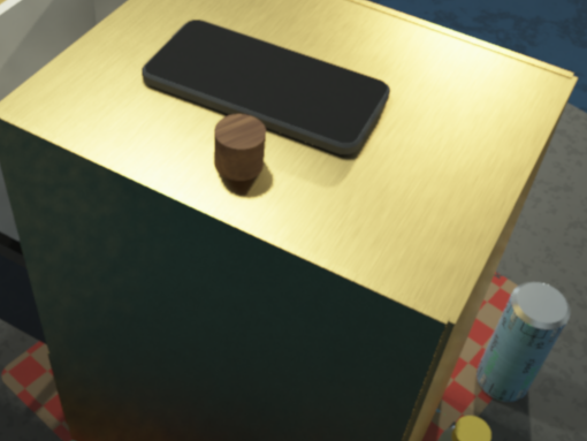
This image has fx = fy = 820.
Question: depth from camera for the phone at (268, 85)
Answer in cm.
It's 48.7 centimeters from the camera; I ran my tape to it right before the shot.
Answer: 48.7 centimeters

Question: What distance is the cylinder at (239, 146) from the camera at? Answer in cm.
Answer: 42.7 centimeters

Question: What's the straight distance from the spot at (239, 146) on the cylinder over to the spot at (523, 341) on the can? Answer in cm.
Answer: 42.3 centimeters

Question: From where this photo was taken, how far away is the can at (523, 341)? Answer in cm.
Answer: 74.6 centimeters

